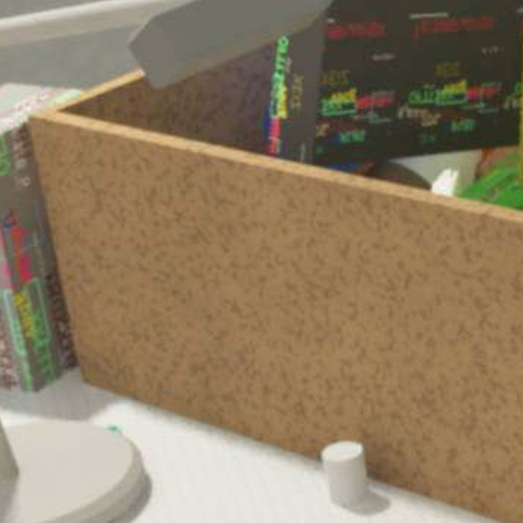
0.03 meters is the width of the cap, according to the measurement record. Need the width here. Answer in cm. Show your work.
Physical size ≈ 3.0 cm (as stated)
Answer: 3.0 cm
